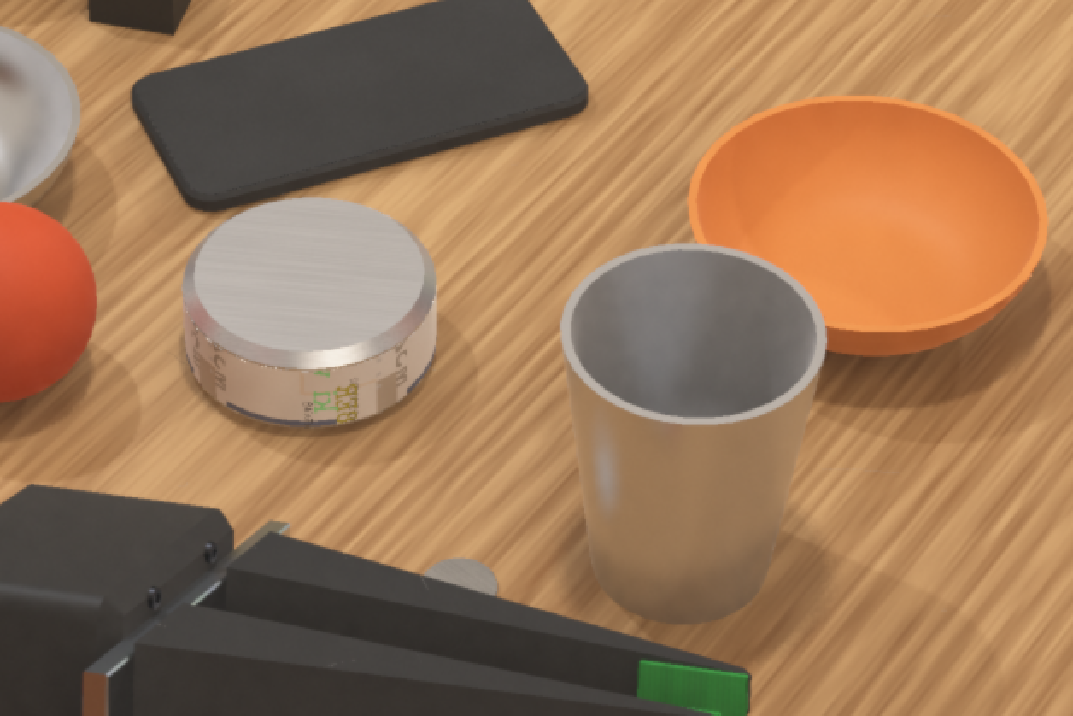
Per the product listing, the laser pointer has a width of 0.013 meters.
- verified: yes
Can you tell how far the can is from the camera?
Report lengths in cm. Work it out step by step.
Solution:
Physical size: about 8.4 cm
Edges: (183, 312), (436, 312)
Apparent size = 436 - 183 = 253 px
Focal length: about 3940 px
Depth = focal length * physical size / apparent size = 3940 * 8.4 / 253 = 130.8 cm
